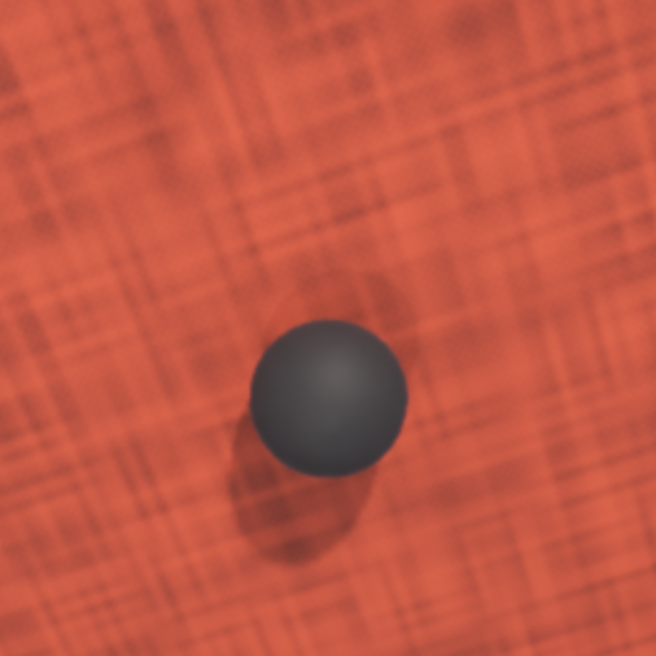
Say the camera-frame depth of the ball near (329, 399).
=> 9.1 inches
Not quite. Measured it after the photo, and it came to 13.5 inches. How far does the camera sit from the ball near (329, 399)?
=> 13.5 inches
